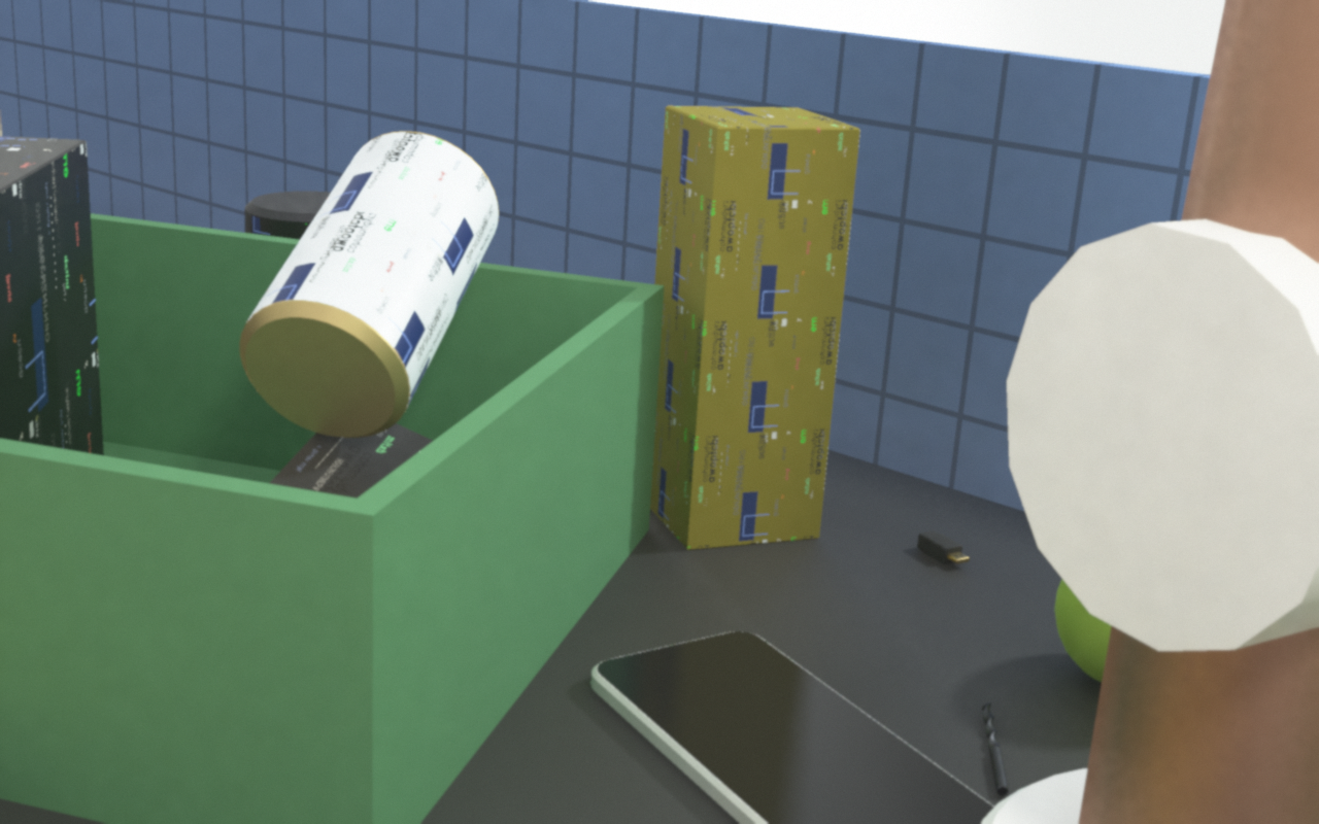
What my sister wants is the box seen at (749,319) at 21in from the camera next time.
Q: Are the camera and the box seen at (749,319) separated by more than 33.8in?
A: nope
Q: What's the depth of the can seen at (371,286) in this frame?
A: 22.2in
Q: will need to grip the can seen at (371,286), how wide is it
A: 2.5in
